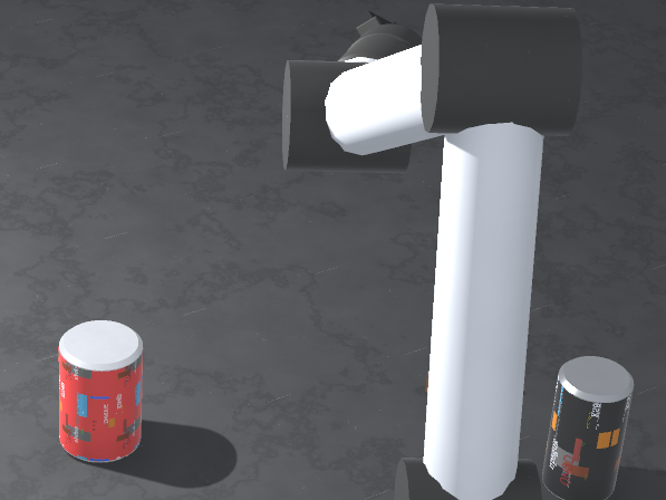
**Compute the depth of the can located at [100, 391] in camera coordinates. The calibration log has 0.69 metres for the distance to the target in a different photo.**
1.74 metres.

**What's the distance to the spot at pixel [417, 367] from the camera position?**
1.94 metres.

